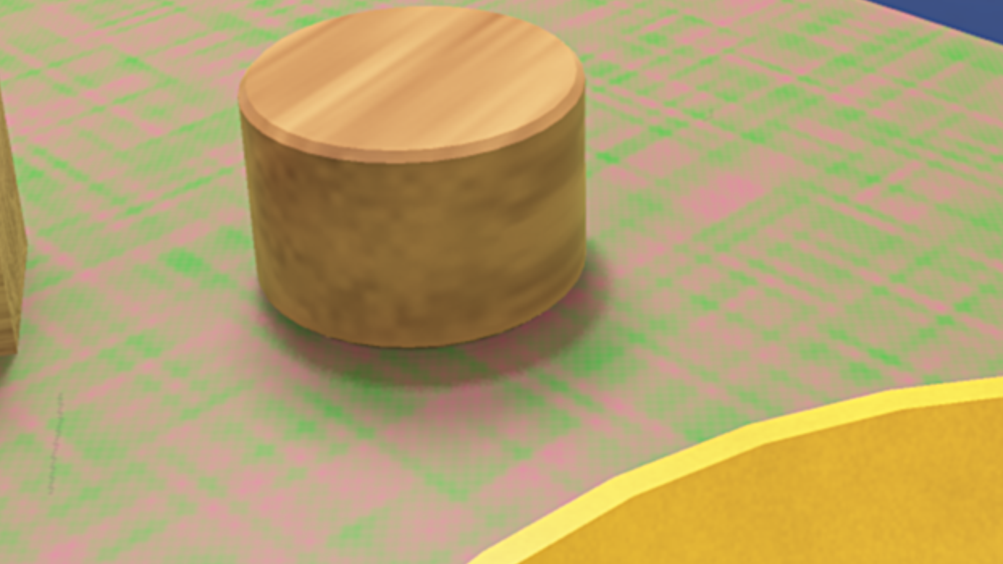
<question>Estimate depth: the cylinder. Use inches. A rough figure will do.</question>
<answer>around 9 inches</answer>
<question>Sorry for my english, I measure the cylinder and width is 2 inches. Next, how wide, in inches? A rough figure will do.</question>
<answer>2 inches</answer>
